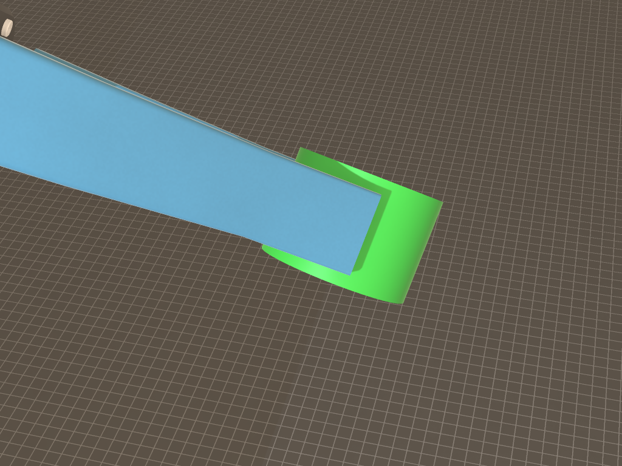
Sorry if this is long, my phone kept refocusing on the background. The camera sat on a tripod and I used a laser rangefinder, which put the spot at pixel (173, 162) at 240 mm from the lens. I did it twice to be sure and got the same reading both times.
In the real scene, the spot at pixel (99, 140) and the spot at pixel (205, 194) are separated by 30 mm, point to point.
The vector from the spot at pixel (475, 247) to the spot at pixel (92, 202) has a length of 674 mm.
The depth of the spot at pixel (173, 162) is 240 mm.
